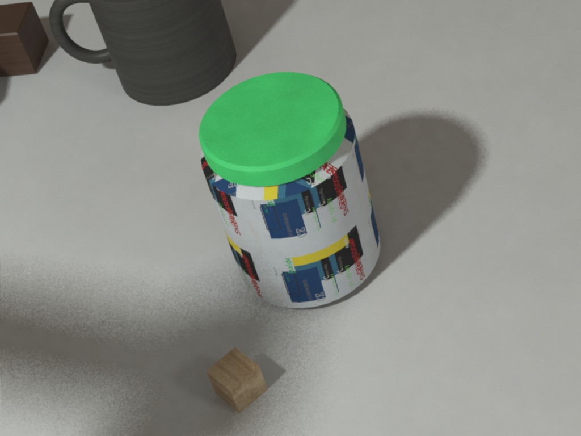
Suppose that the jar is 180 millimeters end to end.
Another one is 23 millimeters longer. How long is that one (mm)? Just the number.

203

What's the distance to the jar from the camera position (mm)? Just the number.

849

